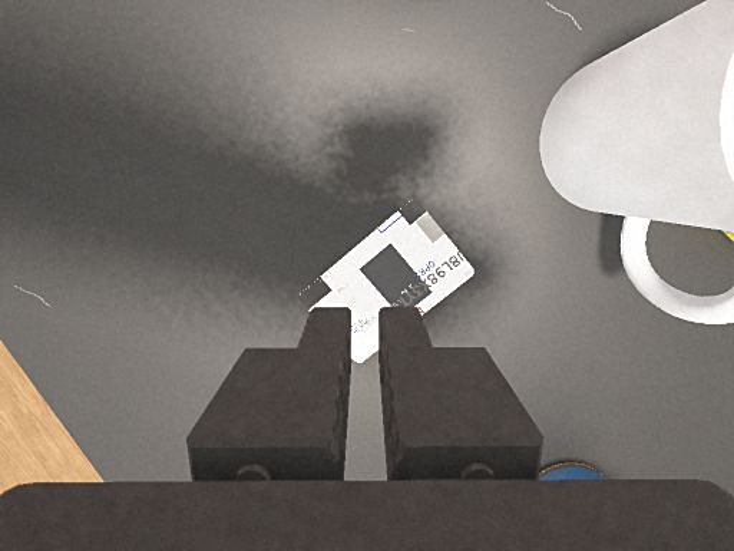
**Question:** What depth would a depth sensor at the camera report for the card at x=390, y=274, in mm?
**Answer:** 227

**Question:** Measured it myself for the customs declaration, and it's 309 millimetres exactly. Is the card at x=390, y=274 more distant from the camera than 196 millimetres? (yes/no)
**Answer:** Yes.

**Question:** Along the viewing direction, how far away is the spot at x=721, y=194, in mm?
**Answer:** 150

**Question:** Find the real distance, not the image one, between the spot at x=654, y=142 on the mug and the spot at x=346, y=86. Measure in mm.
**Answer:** 189

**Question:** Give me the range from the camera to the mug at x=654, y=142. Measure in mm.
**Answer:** 170

